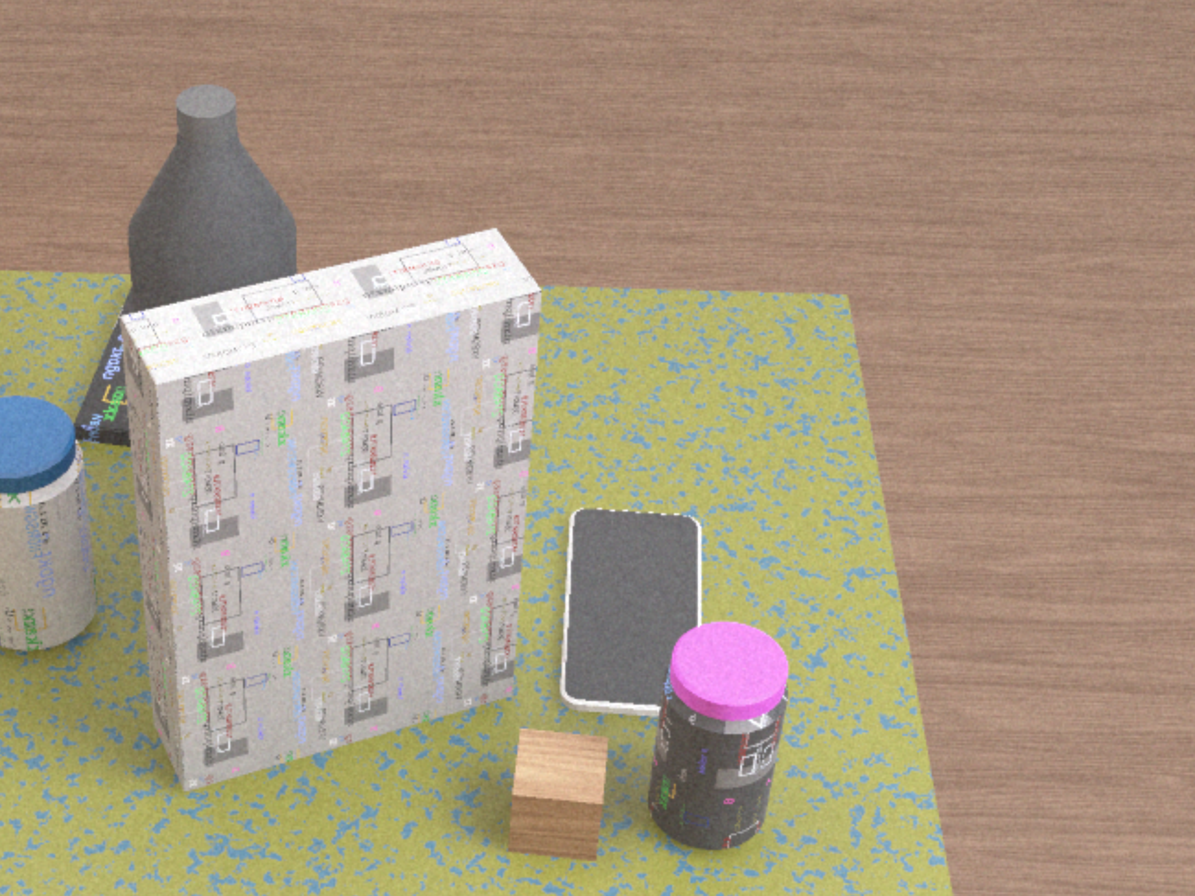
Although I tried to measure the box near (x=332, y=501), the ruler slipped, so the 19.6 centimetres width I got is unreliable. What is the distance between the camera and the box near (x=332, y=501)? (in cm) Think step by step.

Actual size ≈ 20.0 cm
Edges: (139, 526), (526, 494)
Size in pixels = √((526 - 139)² + (526 - 494)²) = 388 px
Focal length ≈ 2380 px
Depth = focal length × actual size / size in pixels = 2380 × 20.0 / 388 = 122.7 cm
